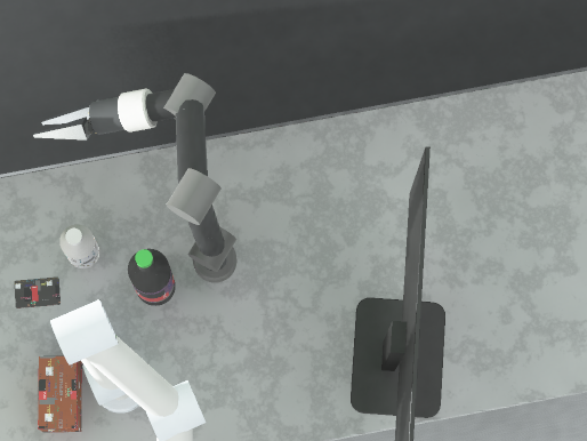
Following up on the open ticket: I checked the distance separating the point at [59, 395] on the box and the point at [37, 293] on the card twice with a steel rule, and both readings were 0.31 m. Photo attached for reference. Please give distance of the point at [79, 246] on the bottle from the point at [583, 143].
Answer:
approx. 1.35 m
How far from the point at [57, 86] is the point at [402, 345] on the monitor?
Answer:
approx. 1.26 m
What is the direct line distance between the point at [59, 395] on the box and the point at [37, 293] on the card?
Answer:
0.31 m
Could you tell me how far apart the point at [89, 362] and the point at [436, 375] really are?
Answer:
approx. 1.01 m
